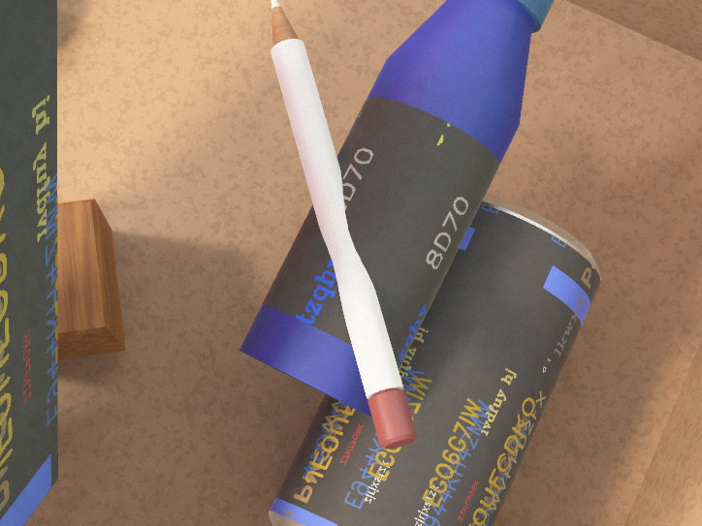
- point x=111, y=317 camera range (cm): 41.2
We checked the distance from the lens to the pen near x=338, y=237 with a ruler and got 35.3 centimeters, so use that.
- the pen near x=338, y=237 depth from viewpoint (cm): 35.3
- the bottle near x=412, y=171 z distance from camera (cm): 35.5
